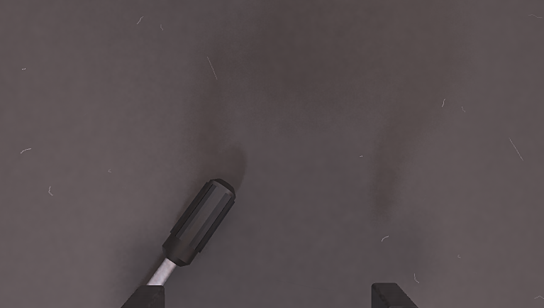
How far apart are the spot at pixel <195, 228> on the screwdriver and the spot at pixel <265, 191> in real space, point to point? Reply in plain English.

1.7 inches

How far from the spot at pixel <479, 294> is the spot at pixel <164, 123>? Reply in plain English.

Looks like 7.6 inches.

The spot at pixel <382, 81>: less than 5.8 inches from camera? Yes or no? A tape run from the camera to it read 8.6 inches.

No.

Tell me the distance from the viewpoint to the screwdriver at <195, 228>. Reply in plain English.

That's 6.3 inches.

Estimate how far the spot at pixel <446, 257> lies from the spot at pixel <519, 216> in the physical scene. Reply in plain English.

Straight line: 2.2 inches.

